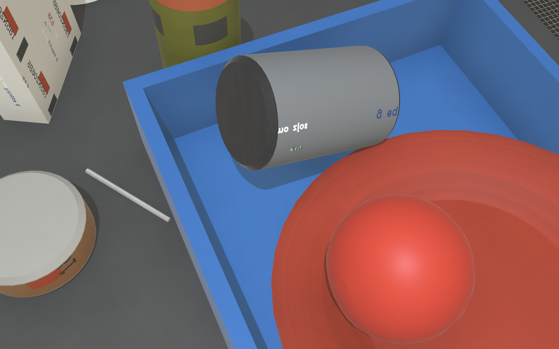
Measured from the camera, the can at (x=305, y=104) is 31 cm away.
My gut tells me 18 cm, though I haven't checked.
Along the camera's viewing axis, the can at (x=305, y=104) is 31 cm out.
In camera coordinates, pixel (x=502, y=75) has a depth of 43 cm.
